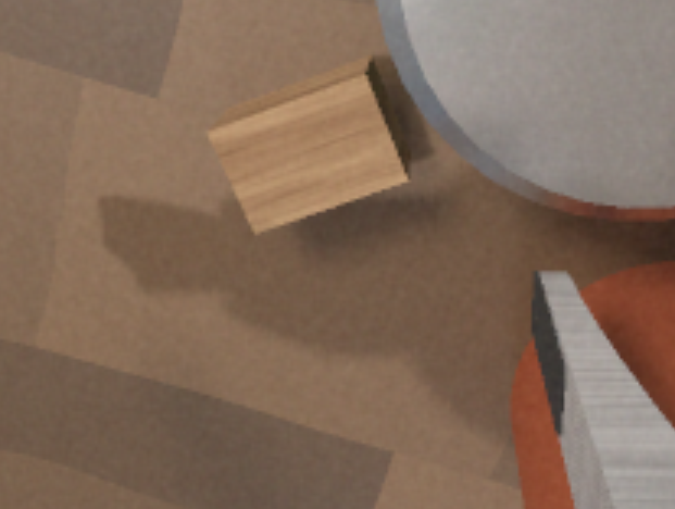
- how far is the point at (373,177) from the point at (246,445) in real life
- Just about 8cm.
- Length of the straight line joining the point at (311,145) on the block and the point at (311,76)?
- roughly 1.8cm
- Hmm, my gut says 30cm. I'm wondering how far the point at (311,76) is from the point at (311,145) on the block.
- 1.8cm
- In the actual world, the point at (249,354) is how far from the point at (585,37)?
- approx 10.6cm
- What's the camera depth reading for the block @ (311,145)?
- 14.6cm, roughly.
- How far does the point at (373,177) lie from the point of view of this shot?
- I'd say 14.7cm.
